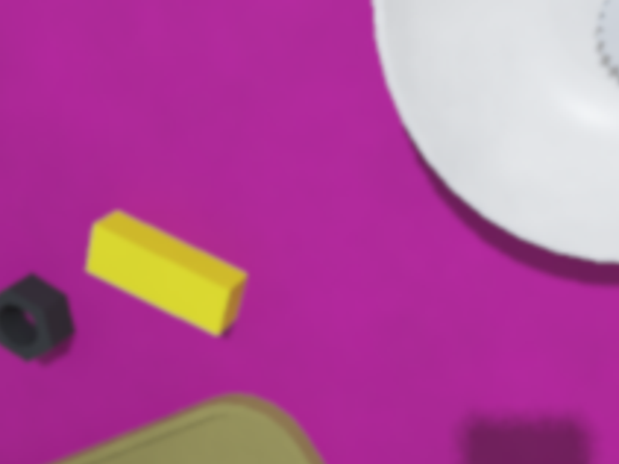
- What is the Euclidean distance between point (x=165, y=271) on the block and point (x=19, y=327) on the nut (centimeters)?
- 11.6 cm
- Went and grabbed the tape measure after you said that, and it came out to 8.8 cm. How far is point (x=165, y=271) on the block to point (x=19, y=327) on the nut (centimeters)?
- 8.8 cm
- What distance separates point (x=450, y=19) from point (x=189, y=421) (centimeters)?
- 19.4 cm
